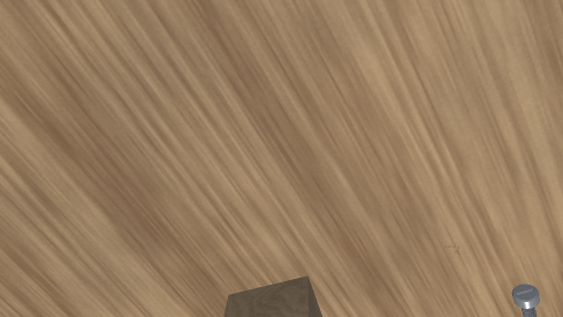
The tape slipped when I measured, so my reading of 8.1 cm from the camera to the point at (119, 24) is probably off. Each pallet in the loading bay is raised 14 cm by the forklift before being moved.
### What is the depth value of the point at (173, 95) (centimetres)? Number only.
11.8

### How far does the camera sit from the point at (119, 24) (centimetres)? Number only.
11.1

